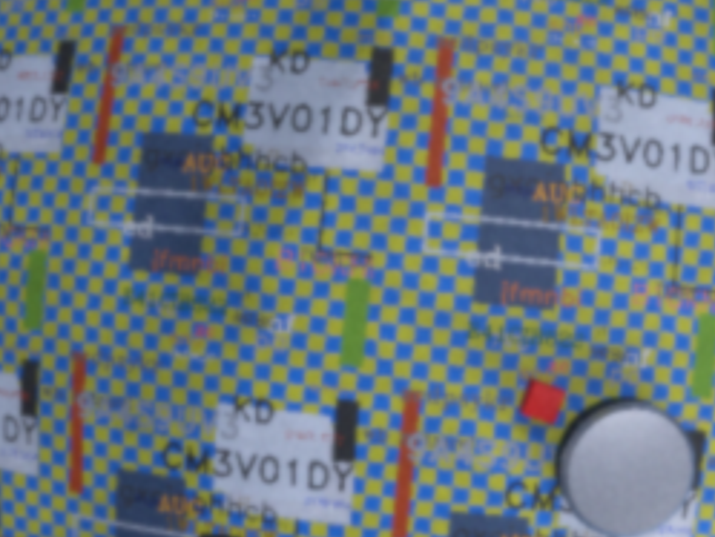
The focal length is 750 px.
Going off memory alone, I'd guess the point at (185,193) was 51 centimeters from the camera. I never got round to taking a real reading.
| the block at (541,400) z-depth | 43 centimeters |
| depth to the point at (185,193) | 48 centimeters |
